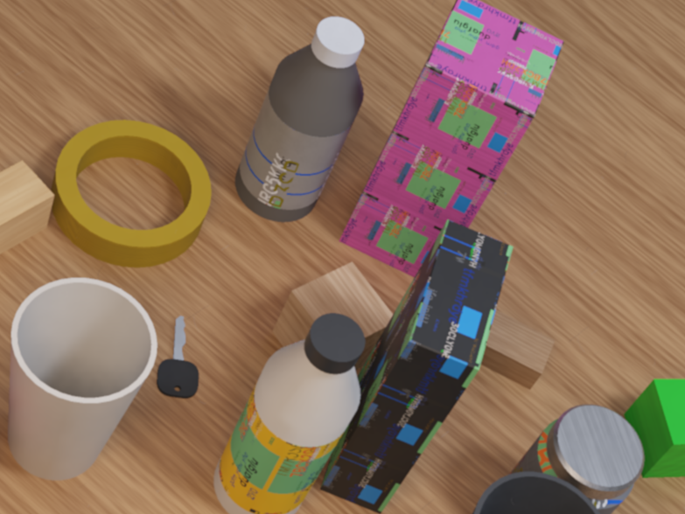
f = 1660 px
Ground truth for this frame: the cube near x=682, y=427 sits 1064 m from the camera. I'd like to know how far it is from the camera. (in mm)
I think there's been a mix-up: it looks like 1064 mm, not 1064 m.

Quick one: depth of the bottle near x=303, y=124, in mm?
1042 mm.

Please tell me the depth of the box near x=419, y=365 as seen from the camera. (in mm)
893 mm.

